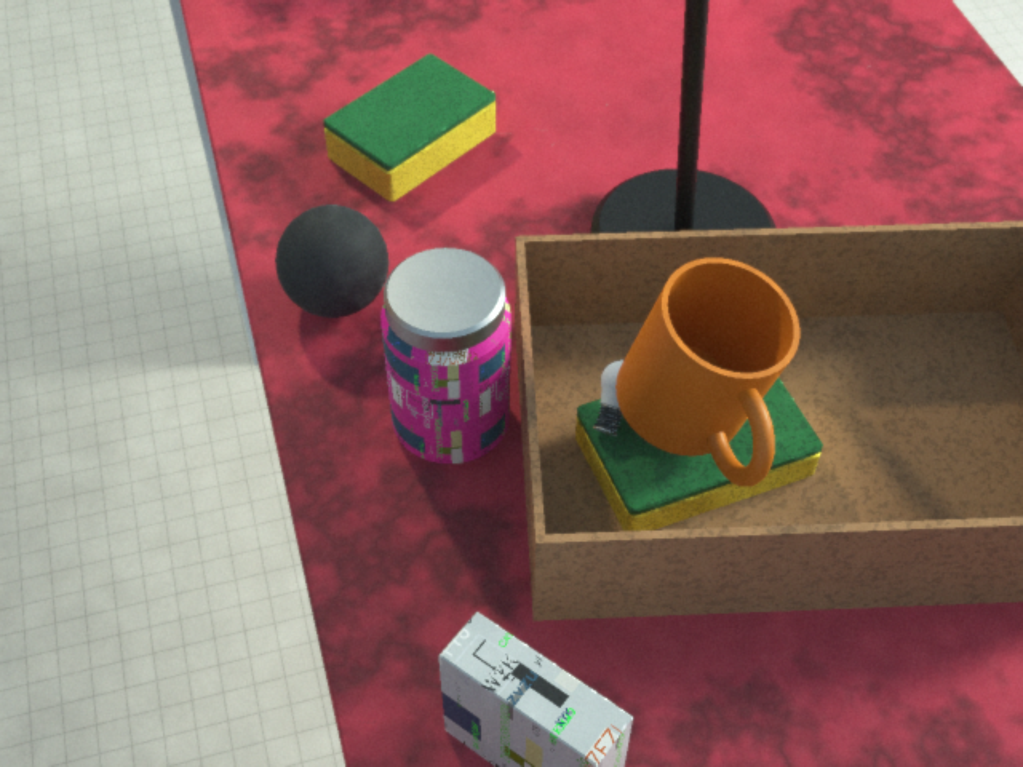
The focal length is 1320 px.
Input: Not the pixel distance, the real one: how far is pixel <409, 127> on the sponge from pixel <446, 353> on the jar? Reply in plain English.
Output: My estimate is 9.9 inches.
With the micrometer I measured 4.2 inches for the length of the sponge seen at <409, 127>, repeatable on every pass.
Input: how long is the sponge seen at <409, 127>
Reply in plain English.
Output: From what you told me, 4.2 inches.
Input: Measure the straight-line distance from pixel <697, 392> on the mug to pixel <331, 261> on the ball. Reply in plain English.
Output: Straight line: 9.5 inches.
